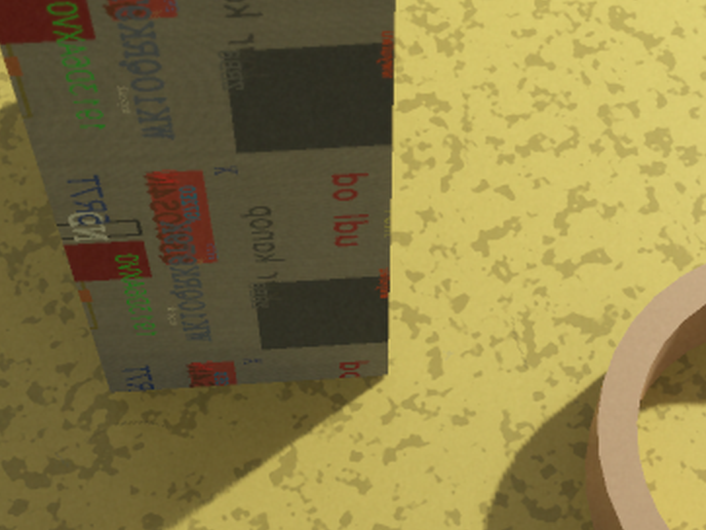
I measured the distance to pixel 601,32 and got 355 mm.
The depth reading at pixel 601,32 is 355 mm.
